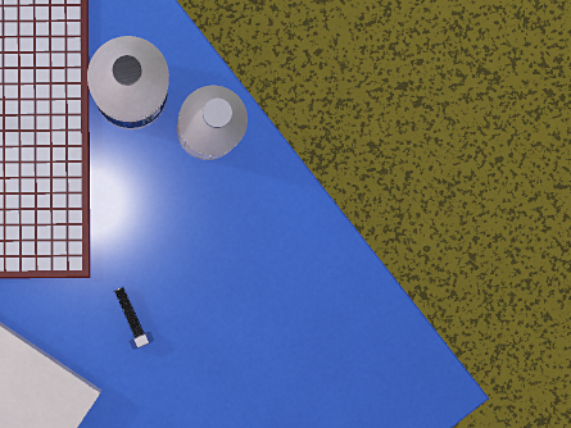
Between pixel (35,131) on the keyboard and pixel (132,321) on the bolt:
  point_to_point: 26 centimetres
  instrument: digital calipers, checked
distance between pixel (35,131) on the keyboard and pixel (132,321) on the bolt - 26 centimetres.
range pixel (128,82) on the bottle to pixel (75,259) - 36 centimetres.
